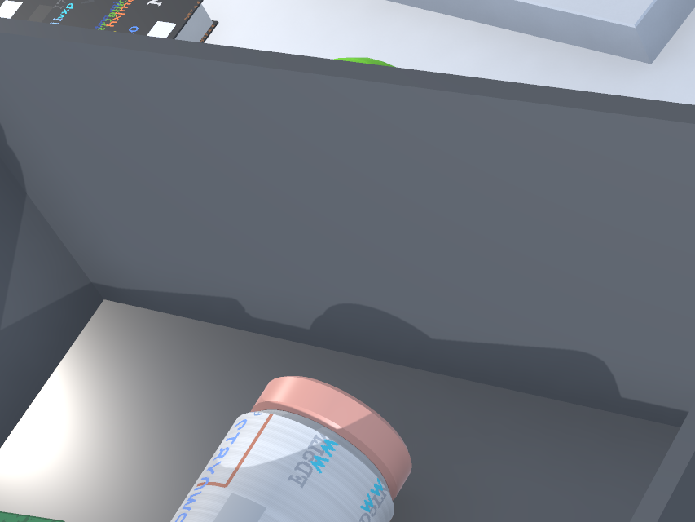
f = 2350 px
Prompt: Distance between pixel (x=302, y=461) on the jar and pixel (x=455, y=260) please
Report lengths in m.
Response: 0.087 m

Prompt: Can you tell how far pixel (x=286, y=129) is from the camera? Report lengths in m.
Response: 0.797 m

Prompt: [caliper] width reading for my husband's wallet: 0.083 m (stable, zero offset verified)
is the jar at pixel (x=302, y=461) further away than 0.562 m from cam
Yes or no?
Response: Yes

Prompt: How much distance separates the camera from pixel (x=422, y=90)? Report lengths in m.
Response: 0.734 m

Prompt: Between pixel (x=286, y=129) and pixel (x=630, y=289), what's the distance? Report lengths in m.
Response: 0.129 m

